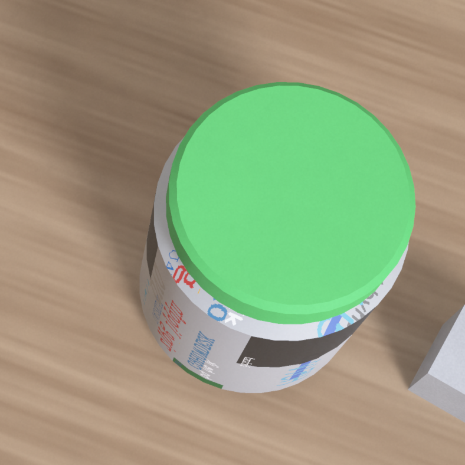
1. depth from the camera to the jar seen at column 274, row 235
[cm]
Roughly 36.7 cm
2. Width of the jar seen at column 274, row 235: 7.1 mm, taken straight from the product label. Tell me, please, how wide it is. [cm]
It looks closer to 7.1 cm, so I'd double-check that 7.1 mm.
